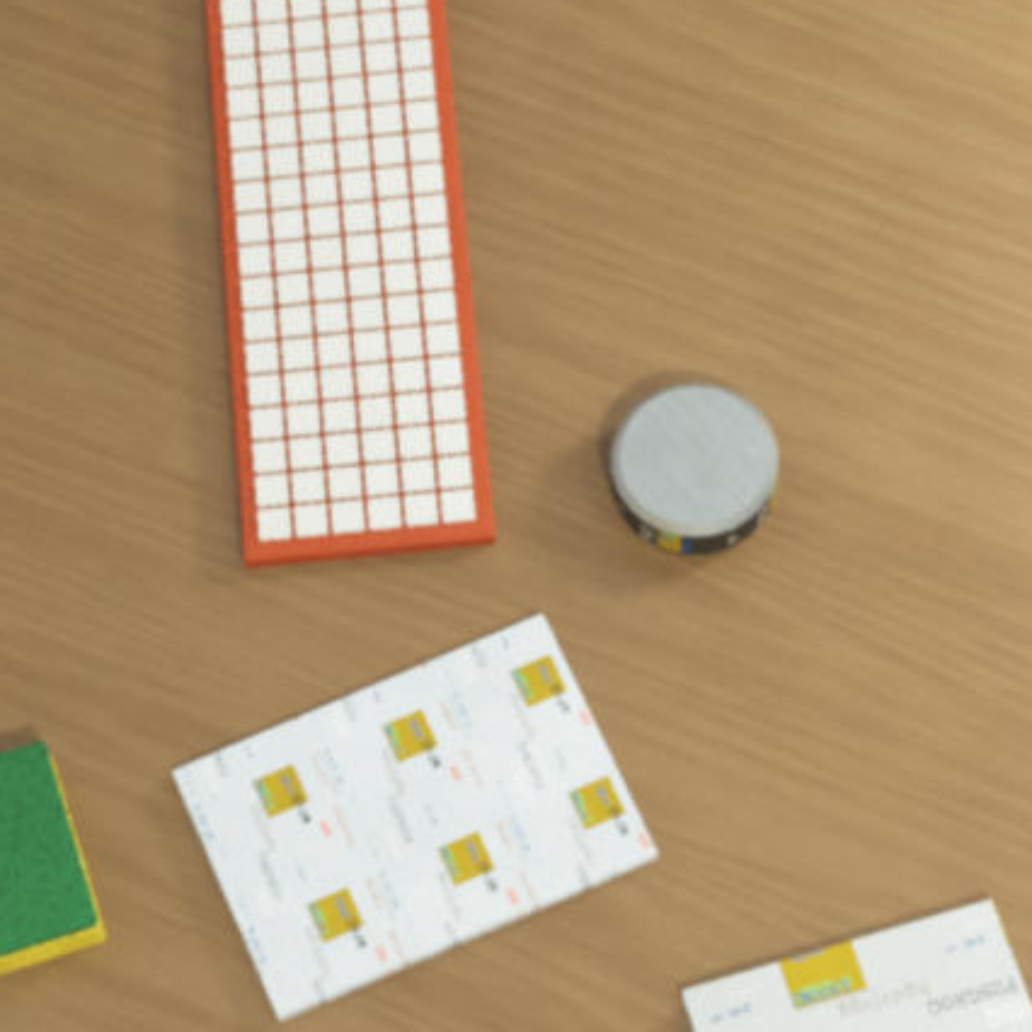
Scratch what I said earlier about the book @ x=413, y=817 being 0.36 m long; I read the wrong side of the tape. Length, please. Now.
0.2 m
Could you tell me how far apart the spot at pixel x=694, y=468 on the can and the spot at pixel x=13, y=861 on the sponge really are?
0.4 m
